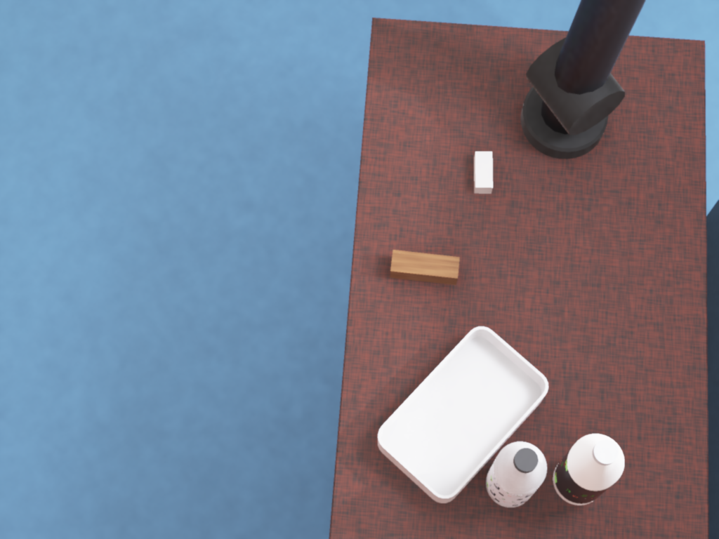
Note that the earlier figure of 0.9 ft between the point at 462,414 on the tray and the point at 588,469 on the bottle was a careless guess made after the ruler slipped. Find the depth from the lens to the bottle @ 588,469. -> 5.4 ft
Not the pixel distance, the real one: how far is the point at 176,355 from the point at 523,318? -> 3.3 ft
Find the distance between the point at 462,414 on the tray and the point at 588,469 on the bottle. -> 0.8 ft
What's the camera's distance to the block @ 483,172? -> 6.3 ft
